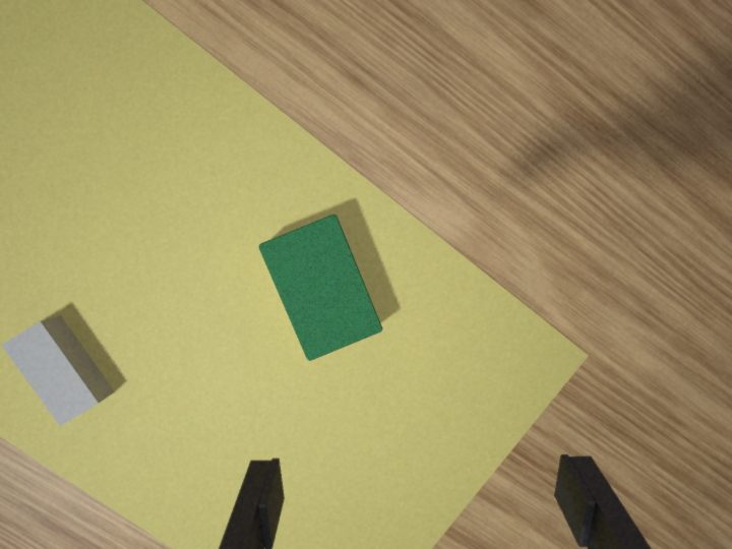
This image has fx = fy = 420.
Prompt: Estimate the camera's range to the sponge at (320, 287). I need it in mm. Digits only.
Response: 295

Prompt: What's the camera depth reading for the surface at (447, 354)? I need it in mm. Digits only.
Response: 330

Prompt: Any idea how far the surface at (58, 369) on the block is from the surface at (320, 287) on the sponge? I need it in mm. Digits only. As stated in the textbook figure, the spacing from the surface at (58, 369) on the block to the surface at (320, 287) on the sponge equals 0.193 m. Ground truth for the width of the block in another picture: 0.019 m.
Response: 193

